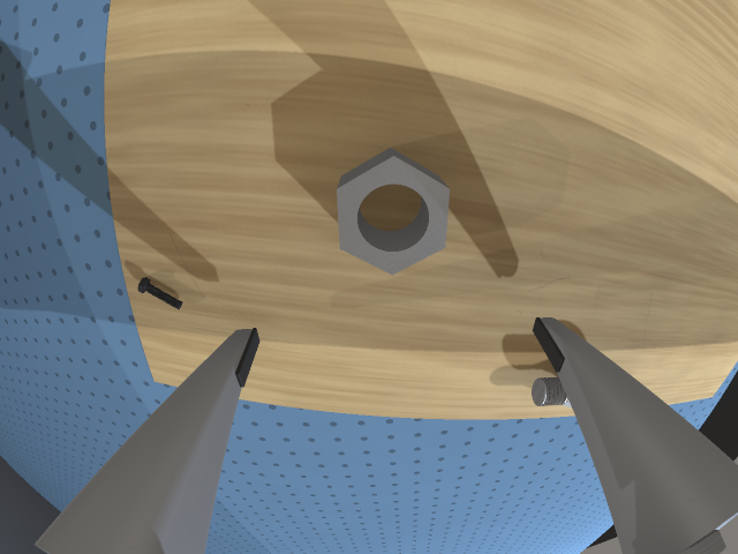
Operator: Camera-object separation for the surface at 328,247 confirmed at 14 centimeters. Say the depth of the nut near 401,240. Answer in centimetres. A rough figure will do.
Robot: The camera is 13 centimeters from the nut near 401,240.
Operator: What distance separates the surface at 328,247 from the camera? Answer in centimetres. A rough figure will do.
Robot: 14 centimeters, going by the figure you gave.
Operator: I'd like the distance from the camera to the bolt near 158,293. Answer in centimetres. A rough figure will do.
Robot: The depth is 15 centimeters.
